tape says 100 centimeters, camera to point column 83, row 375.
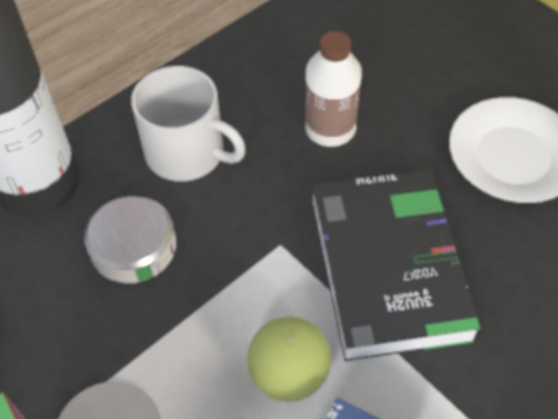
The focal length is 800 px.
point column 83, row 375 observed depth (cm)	100
